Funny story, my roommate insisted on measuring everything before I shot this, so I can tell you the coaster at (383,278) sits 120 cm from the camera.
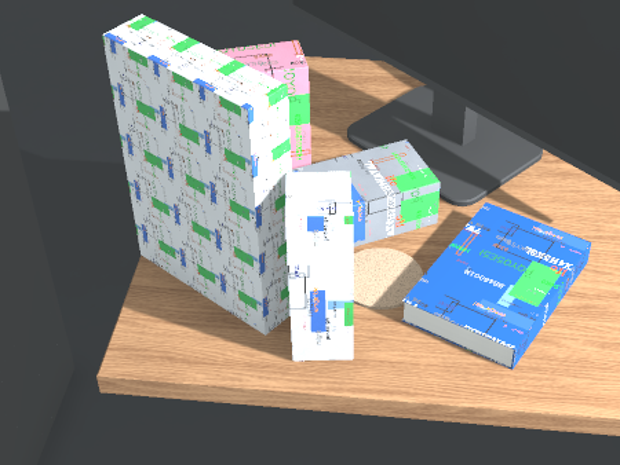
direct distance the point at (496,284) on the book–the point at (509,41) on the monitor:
27.2 cm
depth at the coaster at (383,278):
120 cm
